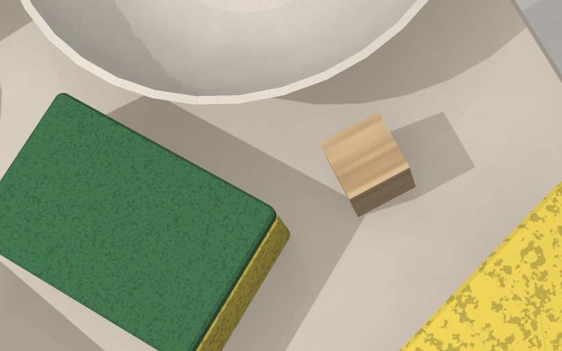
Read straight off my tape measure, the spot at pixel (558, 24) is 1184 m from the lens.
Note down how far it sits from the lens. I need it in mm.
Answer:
I think there's been a mix-up: it looks like 1184 mm, not 1184 m.
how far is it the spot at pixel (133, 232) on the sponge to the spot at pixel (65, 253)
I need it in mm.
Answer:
I'd say 24 mm.
